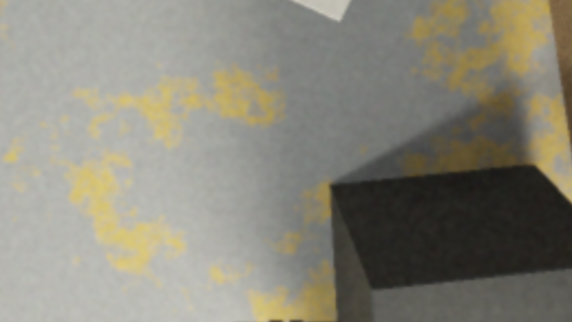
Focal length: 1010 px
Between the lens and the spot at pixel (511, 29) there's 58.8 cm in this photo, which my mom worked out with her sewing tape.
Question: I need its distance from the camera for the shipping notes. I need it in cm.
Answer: 58.8 cm

